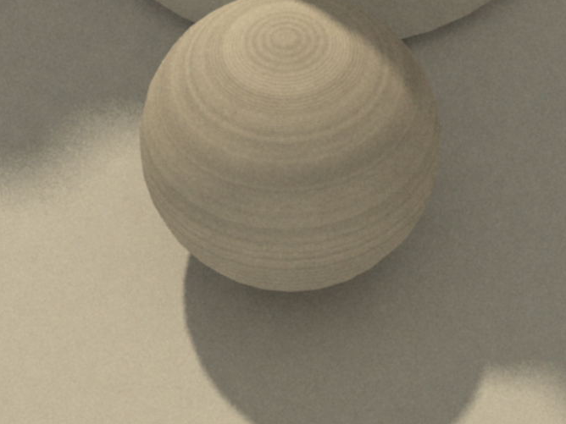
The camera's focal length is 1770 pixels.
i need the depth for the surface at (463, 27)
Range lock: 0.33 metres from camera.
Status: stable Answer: 0.33 metres
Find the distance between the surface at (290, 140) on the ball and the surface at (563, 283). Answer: 0.062 metres
